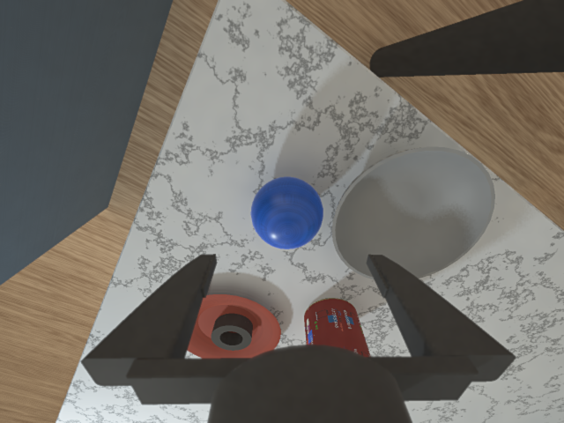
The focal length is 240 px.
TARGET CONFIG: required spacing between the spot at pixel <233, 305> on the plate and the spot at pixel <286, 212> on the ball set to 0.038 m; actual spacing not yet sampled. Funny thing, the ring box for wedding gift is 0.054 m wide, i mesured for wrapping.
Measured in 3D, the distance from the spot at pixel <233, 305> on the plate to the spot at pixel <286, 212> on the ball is 0.198 m.
